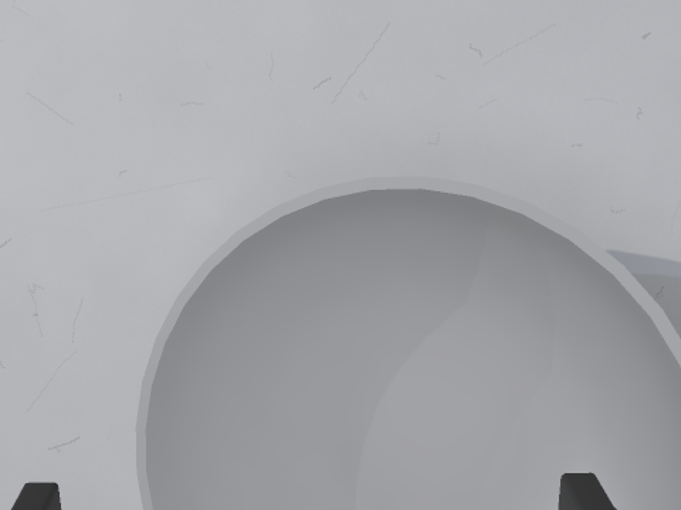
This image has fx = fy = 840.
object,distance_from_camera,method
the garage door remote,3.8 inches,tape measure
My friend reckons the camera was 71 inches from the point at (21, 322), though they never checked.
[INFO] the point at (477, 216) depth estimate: 8.3 inches
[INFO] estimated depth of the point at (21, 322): 11.2 inches
